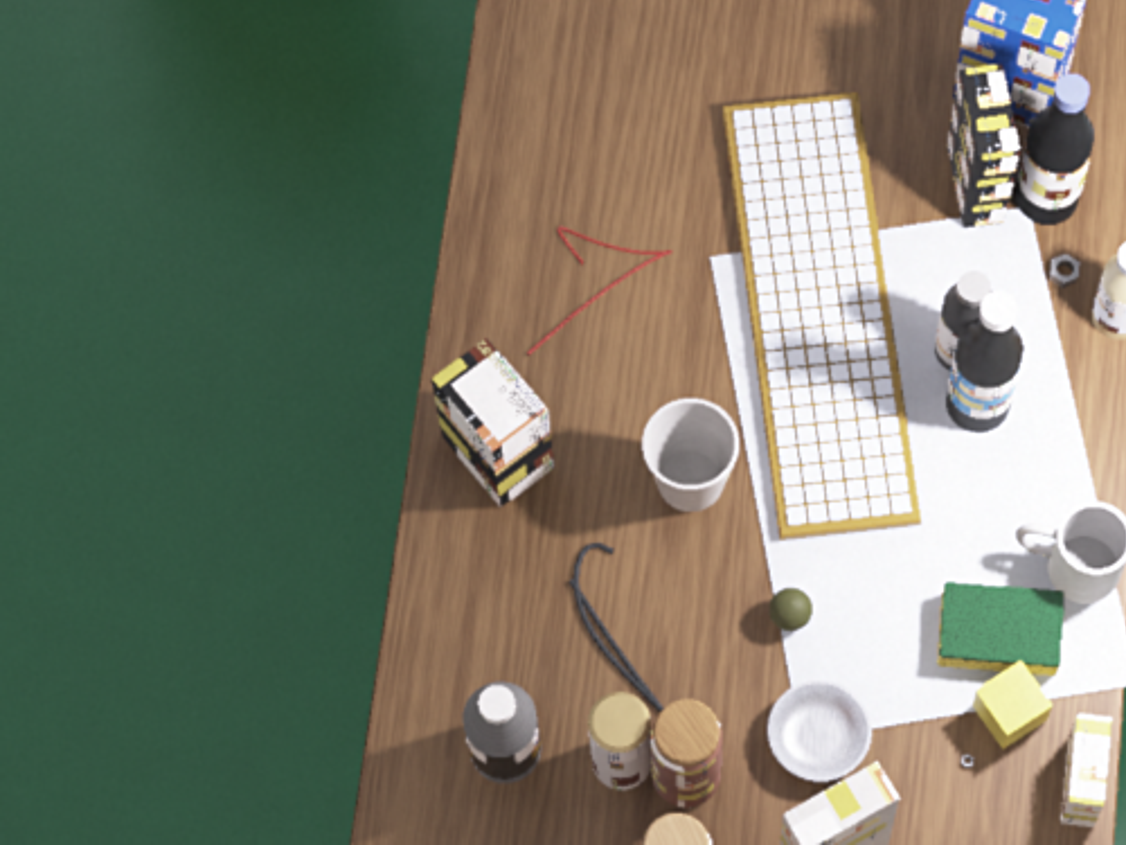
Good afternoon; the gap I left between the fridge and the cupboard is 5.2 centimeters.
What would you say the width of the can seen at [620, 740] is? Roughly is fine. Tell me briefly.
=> Probably around 5 centimeters.
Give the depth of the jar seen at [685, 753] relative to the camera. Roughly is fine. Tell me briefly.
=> 286 centimeters, roughly.
